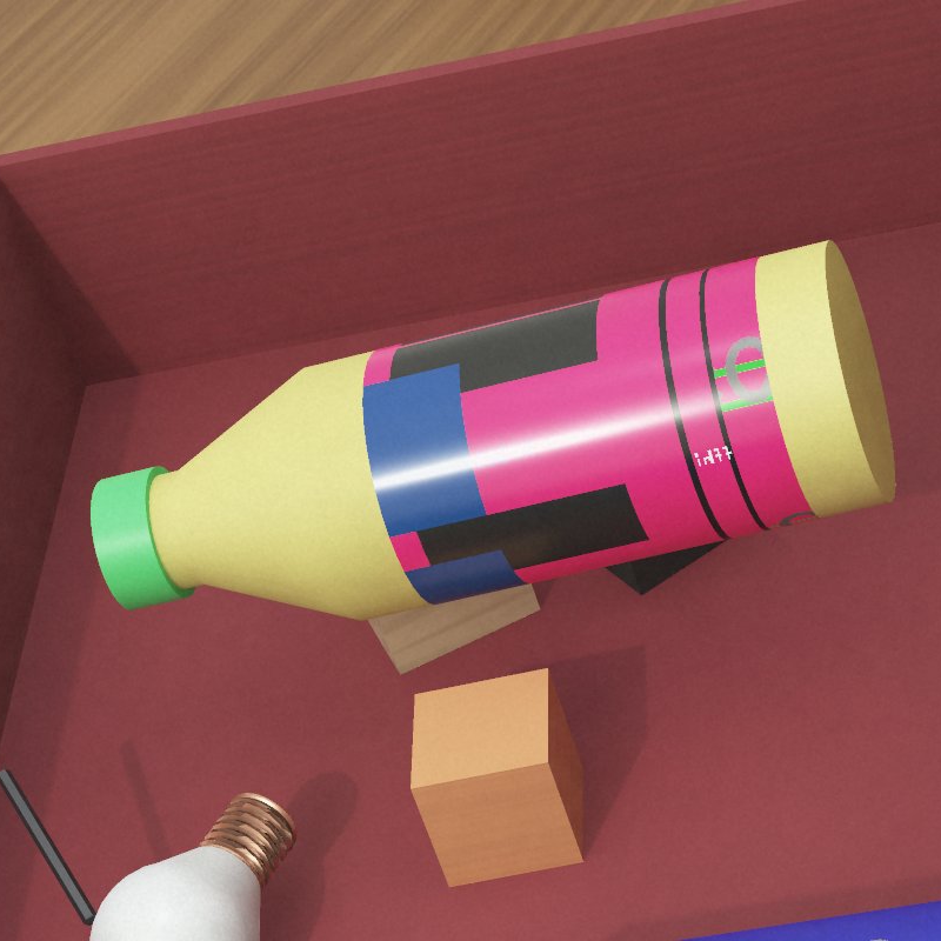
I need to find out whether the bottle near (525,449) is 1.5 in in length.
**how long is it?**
~6.8 in

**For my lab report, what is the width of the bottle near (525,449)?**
~2.2 in

